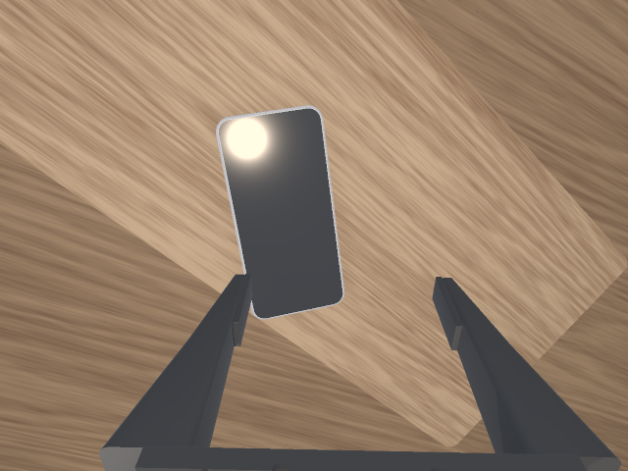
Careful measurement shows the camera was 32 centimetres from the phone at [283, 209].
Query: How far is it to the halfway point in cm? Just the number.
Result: 16
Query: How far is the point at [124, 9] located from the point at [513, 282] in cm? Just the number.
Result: 36.8
